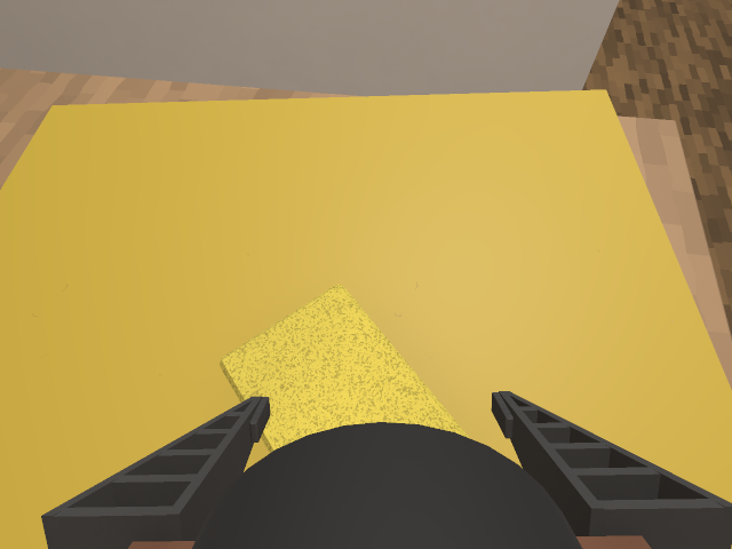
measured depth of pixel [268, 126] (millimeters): 323
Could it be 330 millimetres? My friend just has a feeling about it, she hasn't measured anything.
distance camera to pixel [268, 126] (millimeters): 323
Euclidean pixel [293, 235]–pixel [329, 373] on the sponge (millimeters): 113
